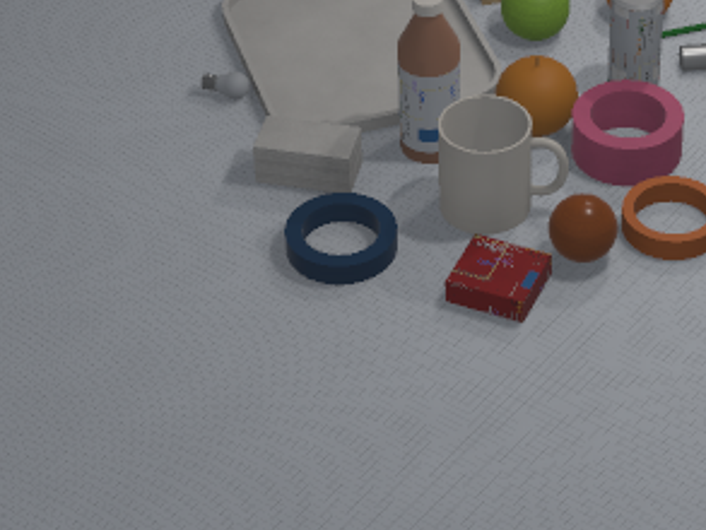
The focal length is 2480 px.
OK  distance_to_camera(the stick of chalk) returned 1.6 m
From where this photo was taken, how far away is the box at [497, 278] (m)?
2.3

